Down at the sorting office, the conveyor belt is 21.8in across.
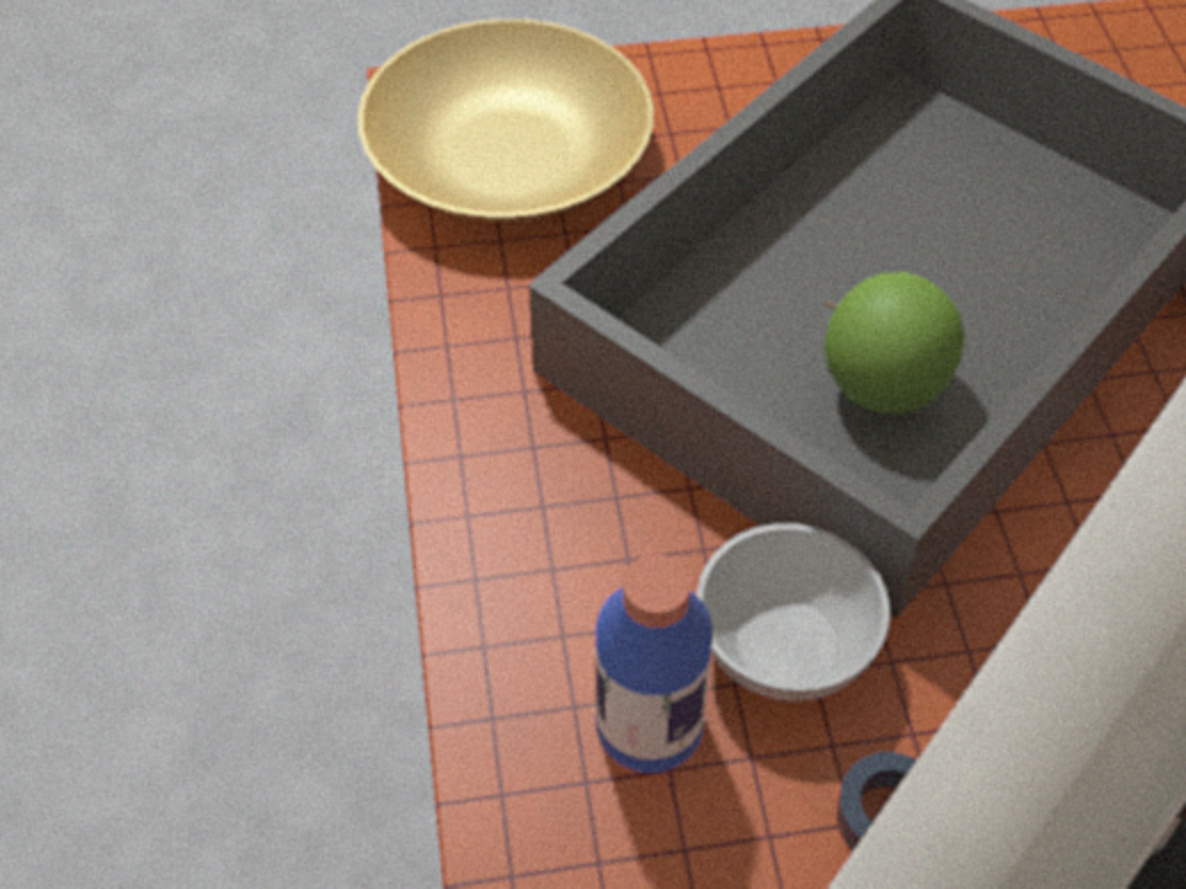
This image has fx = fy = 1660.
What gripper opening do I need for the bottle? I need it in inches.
2in.
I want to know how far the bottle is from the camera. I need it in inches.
29.3in.
